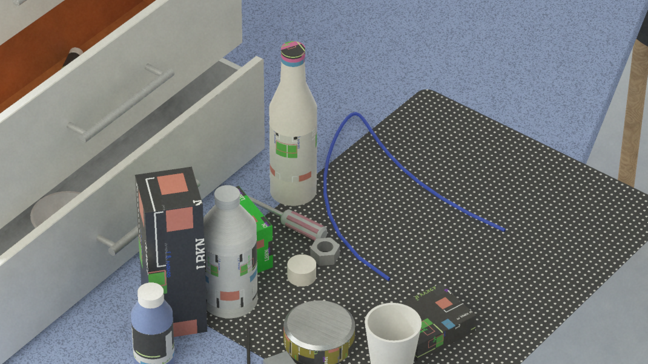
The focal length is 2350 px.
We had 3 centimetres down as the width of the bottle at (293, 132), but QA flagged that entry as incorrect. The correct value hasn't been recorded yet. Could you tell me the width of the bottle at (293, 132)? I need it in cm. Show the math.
Depth ≈ 293.3 cm
Edge pixels: (269, 123), (317, 123)
Apparent size = 317 − 269 = 48 px
Physical size = depth × apparent size / focal length = 293.3 × 48 / 2350 = 6.0 cm
